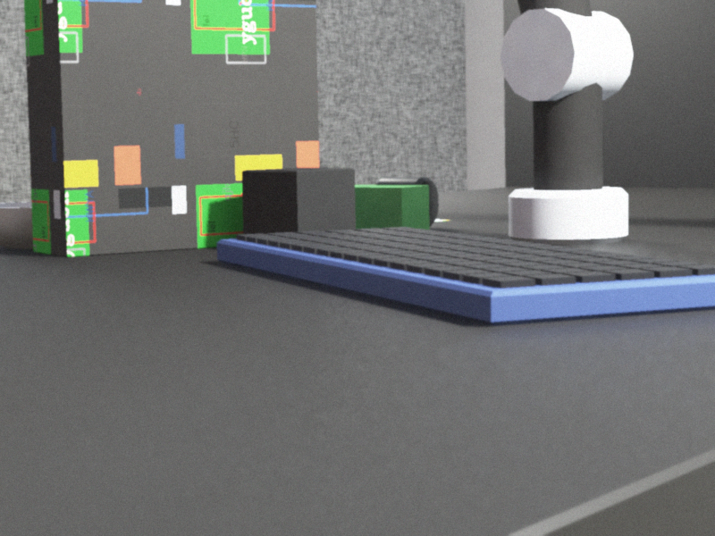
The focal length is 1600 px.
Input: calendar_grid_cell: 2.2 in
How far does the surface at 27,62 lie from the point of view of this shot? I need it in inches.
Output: 41.8 in
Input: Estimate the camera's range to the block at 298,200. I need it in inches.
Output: 40.3 in
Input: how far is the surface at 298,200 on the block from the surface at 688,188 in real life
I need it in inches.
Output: 37.3 in
